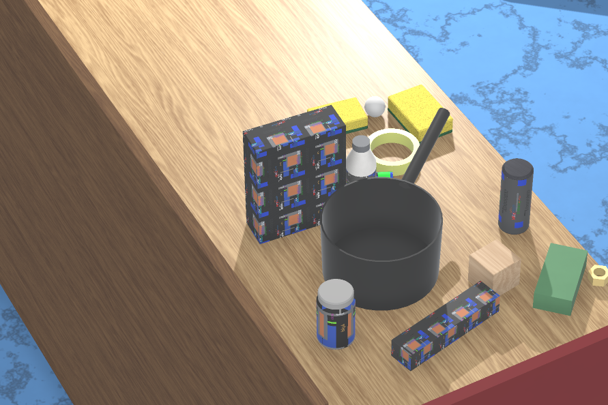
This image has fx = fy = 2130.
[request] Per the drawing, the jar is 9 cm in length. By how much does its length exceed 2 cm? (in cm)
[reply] 7 cm
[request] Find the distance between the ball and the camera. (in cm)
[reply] 294 cm
